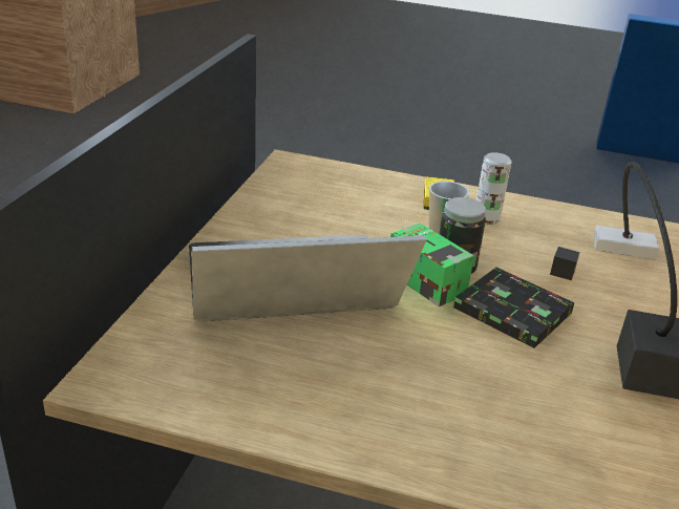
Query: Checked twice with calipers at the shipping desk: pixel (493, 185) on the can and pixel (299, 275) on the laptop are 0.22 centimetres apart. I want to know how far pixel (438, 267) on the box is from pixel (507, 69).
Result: Looks like 346.6 centimetres.
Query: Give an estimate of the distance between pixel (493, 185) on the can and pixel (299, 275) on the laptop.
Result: Roughly 52 centimetres. The 0.22 centimetres figure must have the wrong number or unit.
